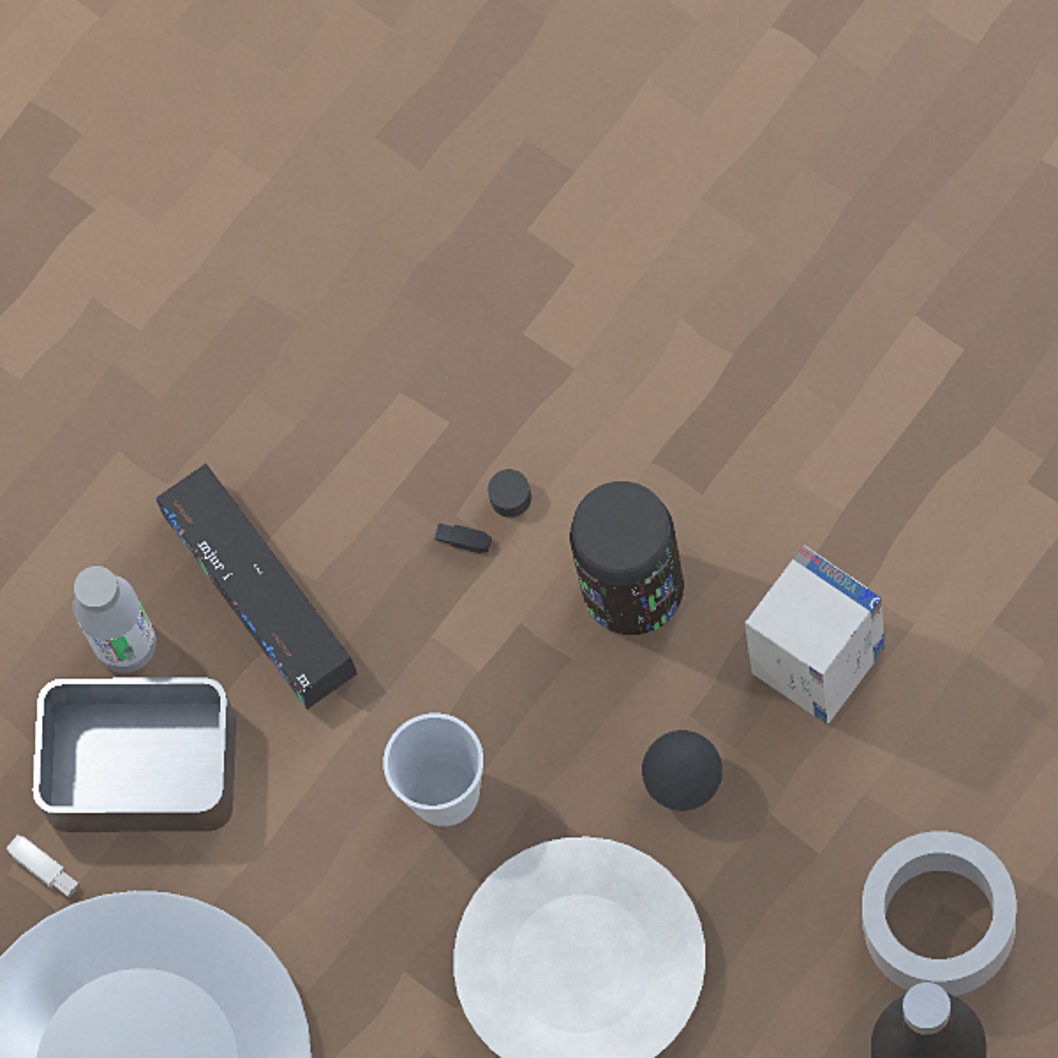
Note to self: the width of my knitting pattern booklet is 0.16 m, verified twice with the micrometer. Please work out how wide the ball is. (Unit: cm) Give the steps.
Depth ≈ 359.4 cm
Edges: (642, 770), (722, 770)
Size in pixels = 722 - 642 = 80 px
Focal length ≈ 5150 px
Real size = depth × size in pixels / focal length = 359.4 × 80 / 5150 = 5.6 cm
